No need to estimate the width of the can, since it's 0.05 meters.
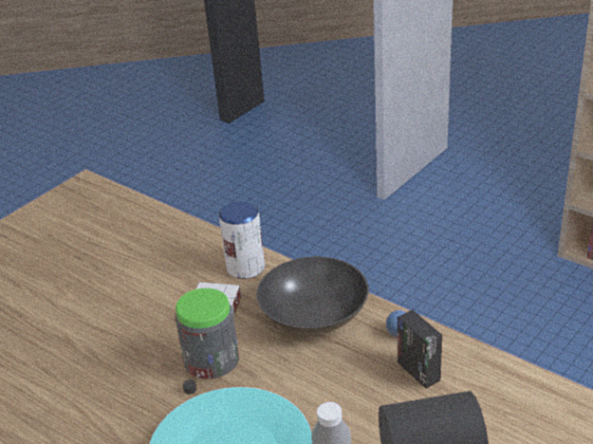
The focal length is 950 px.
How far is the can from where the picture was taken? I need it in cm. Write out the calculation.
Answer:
True span: about 5.0 cm (from the question)
Edge pixels: (223, 242), (260, 237)
Span in the image = sqrt((260 - 223)^2 + (242 - 237)^2) = 37 px
Depth = focal length * true span / span in the image = 950 * 5.0 / 37 = 128.4 cm
